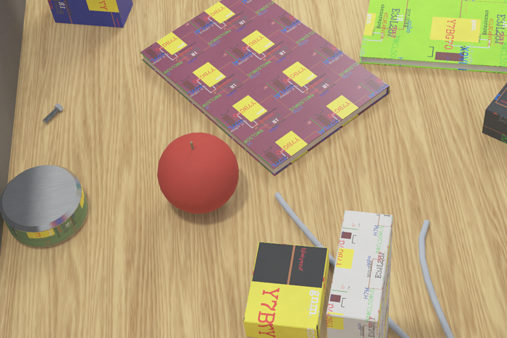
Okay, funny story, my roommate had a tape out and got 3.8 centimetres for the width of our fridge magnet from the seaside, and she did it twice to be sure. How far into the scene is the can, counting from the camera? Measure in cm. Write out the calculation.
Real size: about 8.3 cm
Edges: (4, 221), (82, 190)
Size in pixels = sqrt((82 - 4)^2 + (221 - 190)^2) = 84 px
Focal length: about 950 px
Distance from the camera = focal length * real size / size in pixels = 950 * 8.3 / 84 = 93.9 cm
